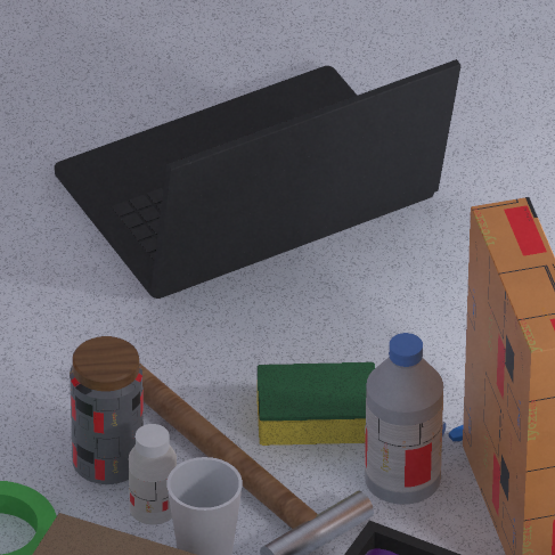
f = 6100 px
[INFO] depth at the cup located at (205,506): 17.8 feet
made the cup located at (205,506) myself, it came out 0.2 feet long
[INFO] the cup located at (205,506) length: 0.2 feet
